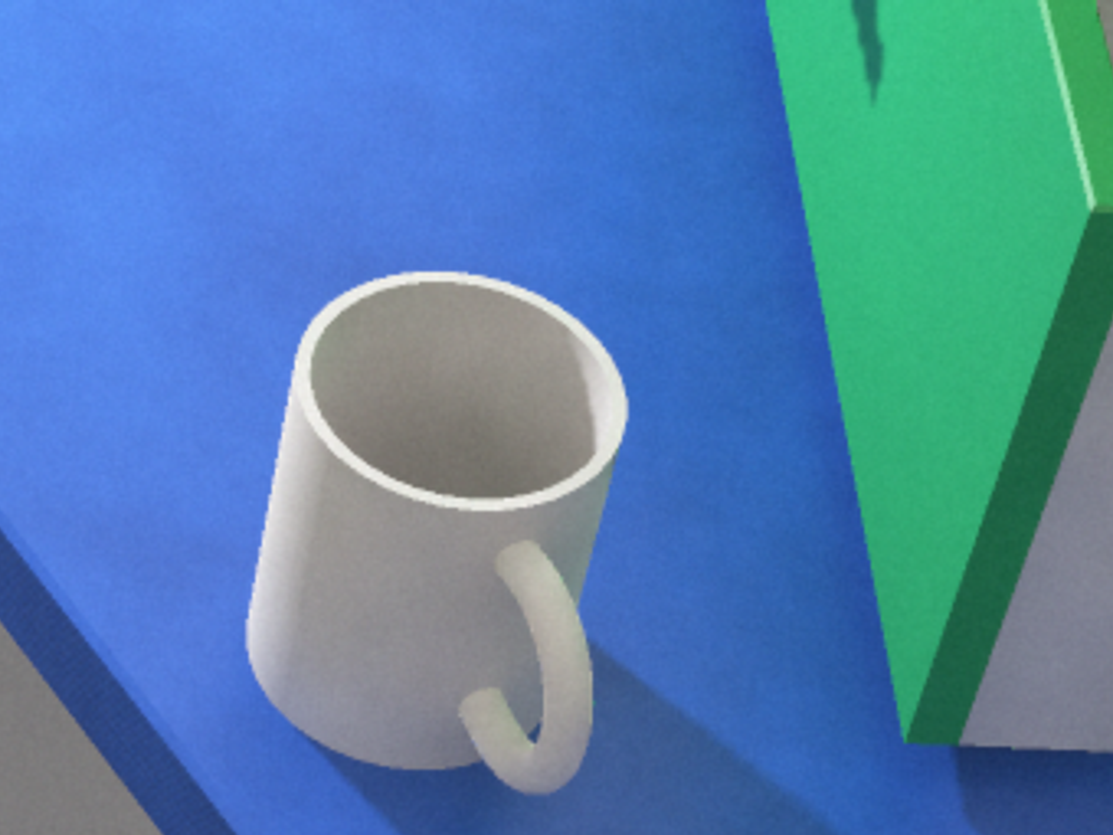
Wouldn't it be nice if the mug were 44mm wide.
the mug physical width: 66mm.
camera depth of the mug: 948mm.
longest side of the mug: 104mm.
